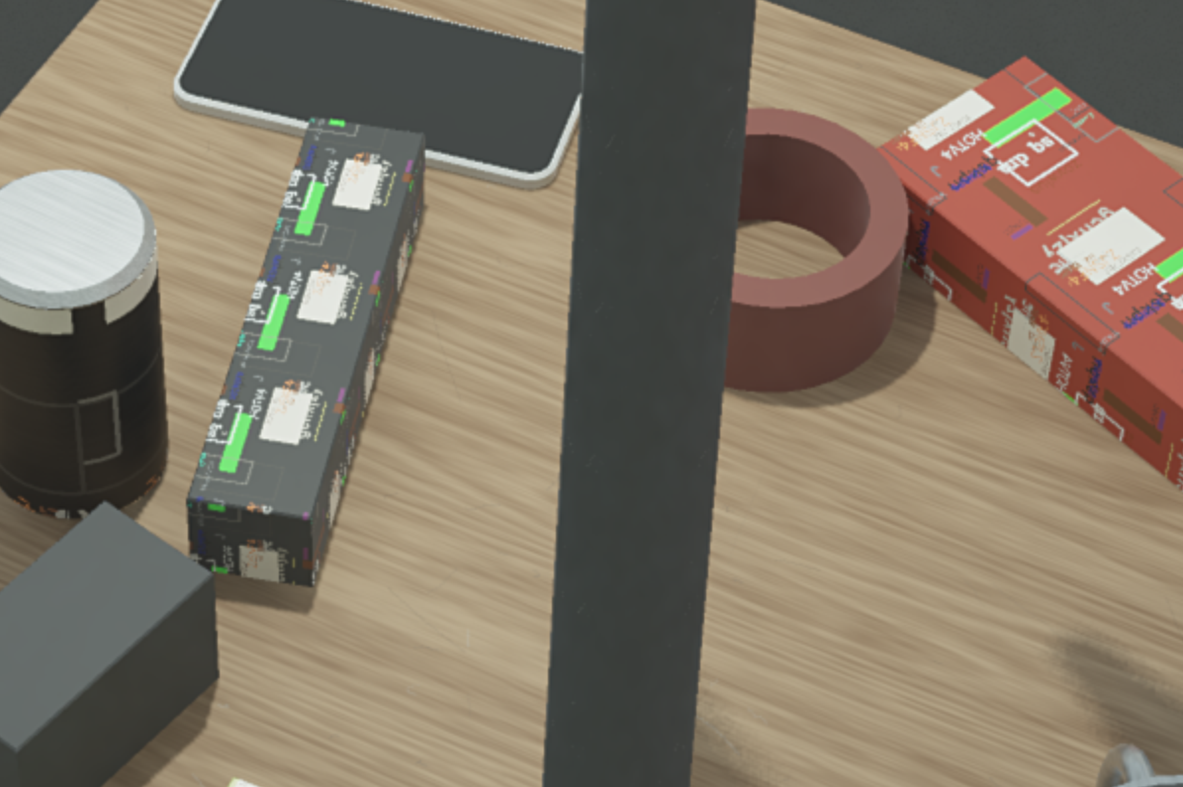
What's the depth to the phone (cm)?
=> 154 cm.
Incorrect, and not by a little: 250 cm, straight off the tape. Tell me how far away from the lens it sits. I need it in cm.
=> 250 cm.
